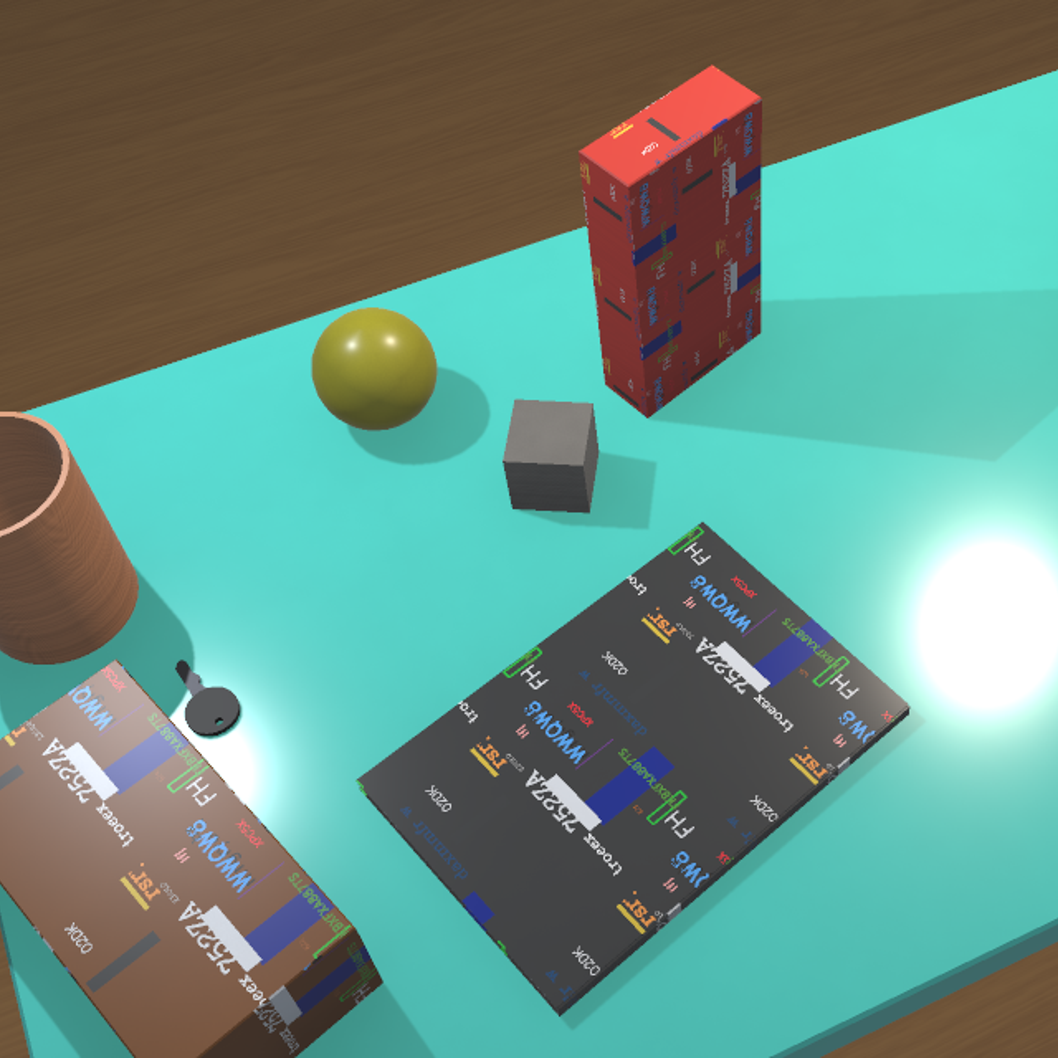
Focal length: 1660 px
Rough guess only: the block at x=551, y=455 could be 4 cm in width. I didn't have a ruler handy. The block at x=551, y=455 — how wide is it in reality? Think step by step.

Distance from the camera ≈ 86.5 cm
Opposite edges: (505, 453), (597, 458)
Size in pixels = √((597 − 505)² + (458 − 453)²) = 92 px
Physical size = distance from the camera × size in pixels / focal length = 86.5 × 92 / 1660 = 4.8 cm
